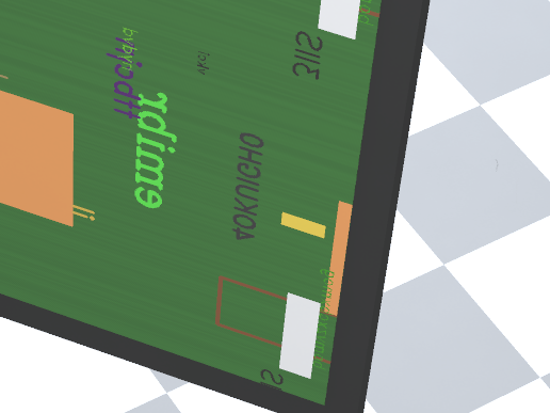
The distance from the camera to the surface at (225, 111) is 56.2 centimetres.
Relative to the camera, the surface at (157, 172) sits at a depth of 58.7 centimetres.
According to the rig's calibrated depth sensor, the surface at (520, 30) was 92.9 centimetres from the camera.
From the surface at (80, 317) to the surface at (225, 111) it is 10.4 centimetres.
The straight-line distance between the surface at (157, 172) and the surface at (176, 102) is 2.7 centimetres.
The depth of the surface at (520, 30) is 92.9 centimetres.
